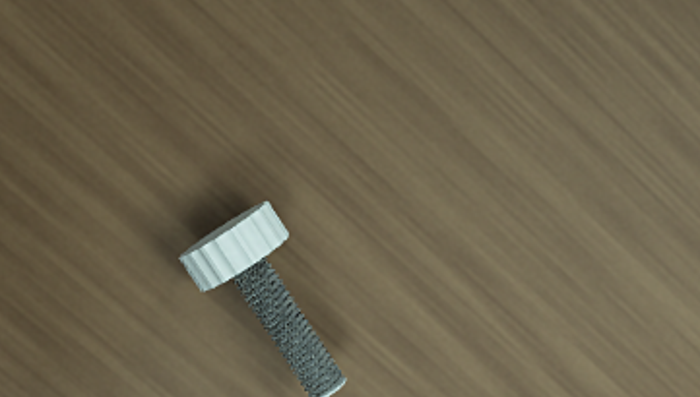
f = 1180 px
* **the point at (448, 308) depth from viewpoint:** 17.4 cm
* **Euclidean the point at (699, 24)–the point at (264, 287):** 7.5 cm
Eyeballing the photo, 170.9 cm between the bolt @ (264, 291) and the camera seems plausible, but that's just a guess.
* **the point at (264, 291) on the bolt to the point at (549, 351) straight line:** 4.5 cm
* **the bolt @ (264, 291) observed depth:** 16.2 cm
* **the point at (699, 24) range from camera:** 17.5 cm
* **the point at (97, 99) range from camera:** 16.7 cm
